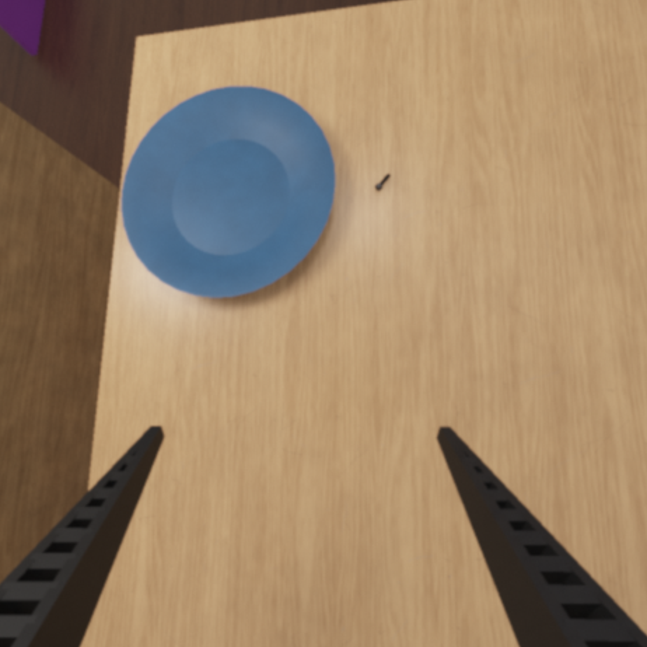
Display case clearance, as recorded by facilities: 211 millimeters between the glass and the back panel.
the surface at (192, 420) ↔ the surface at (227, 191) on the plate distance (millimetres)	282
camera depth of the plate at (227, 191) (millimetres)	369
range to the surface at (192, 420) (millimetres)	349
